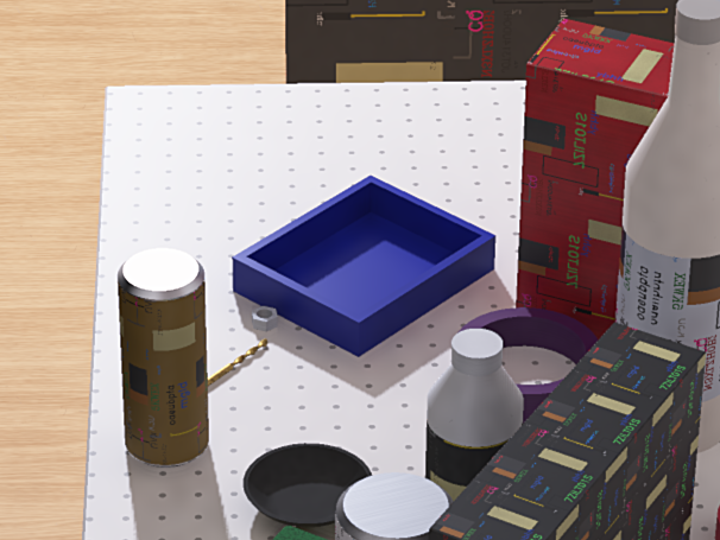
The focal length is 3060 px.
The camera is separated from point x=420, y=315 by 2.04 m.
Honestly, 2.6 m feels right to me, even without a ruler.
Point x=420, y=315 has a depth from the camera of 2.04 m.
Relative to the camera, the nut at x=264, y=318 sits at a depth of 2.03 m.
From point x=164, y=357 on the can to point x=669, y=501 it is 0.32 m.
